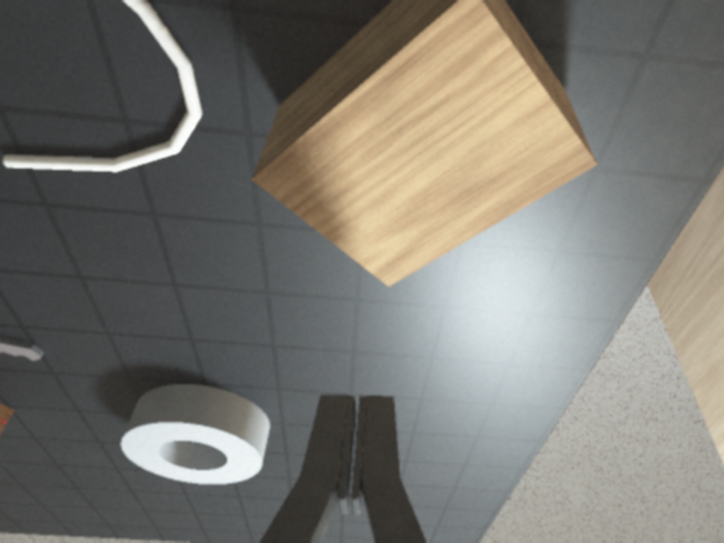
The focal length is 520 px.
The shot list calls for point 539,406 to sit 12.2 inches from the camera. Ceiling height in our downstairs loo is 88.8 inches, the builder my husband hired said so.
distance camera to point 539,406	9.4 inches
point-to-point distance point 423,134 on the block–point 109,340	6.8 inches
